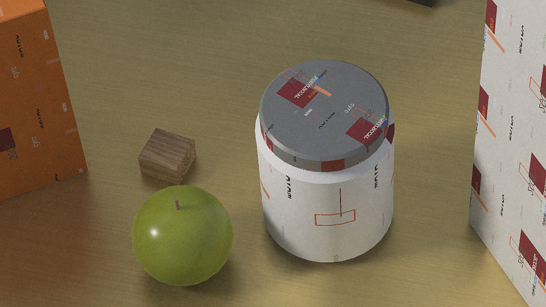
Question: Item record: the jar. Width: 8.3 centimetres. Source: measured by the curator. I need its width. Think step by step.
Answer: Real size = 8.3 cm (as stated)
No estimate is needed, so the answer is 8.3 cm.
